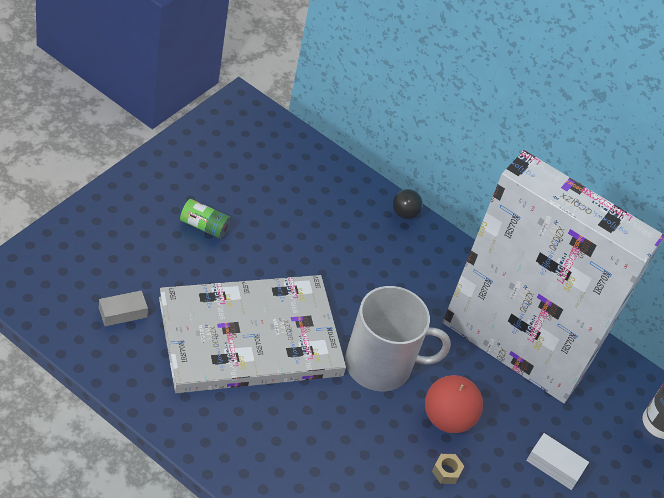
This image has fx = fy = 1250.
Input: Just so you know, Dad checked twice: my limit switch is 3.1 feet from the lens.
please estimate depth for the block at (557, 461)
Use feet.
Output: 5.1
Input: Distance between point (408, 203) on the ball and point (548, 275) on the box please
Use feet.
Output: 1
